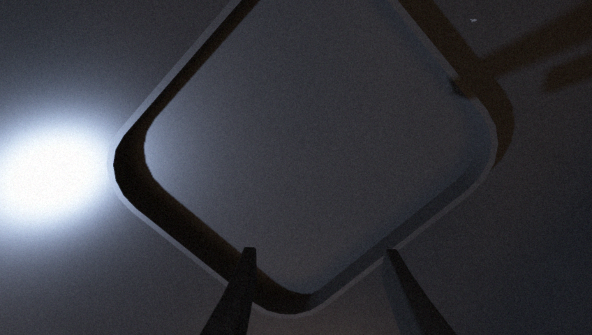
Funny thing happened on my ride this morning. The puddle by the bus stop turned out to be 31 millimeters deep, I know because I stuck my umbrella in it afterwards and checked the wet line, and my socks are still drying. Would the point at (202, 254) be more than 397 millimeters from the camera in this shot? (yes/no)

No.

